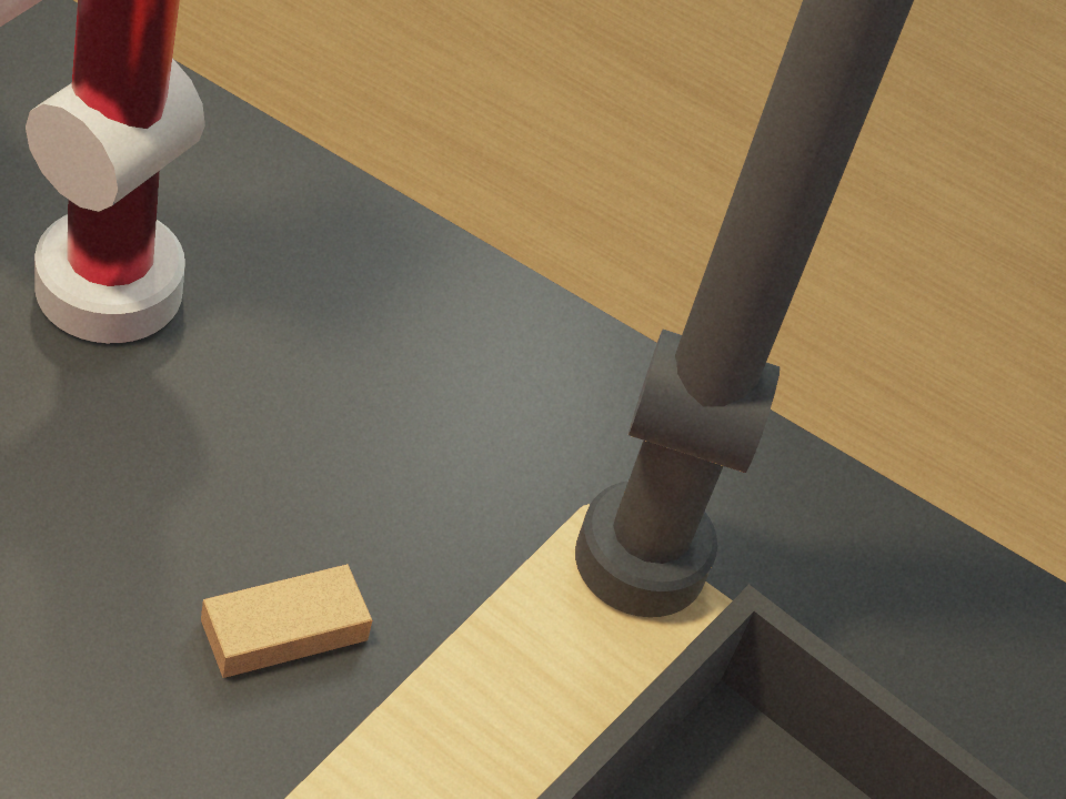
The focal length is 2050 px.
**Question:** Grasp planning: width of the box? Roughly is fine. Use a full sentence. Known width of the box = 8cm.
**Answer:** For the box, the width is 8cm.

